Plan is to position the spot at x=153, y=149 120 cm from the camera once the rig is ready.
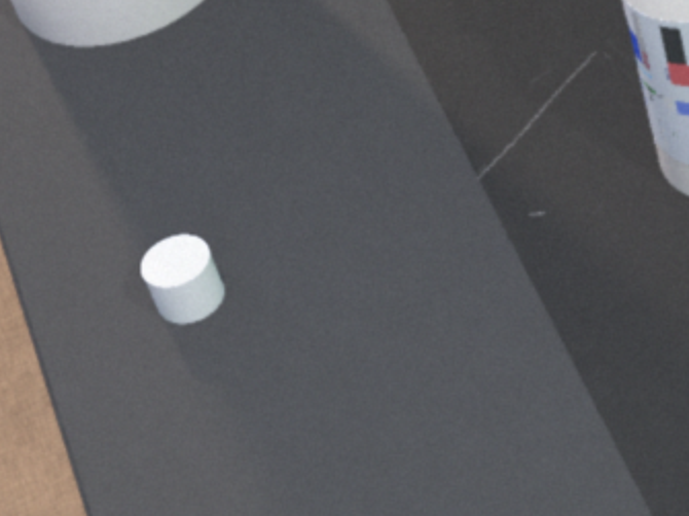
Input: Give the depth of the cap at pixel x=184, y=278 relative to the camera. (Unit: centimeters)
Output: roughly 83.8 cm
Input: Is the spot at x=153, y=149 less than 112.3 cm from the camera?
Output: yes
